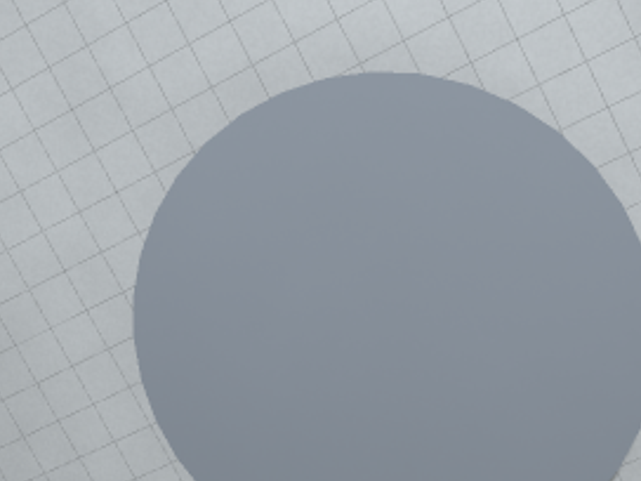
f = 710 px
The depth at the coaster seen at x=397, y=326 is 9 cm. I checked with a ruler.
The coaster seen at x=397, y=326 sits 9 cm from the camera.
